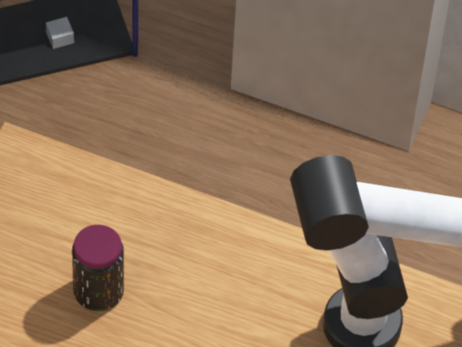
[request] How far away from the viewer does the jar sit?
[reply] Depth: 13.7ft.
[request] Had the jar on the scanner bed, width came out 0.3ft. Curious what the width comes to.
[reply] 0.3ft wide.
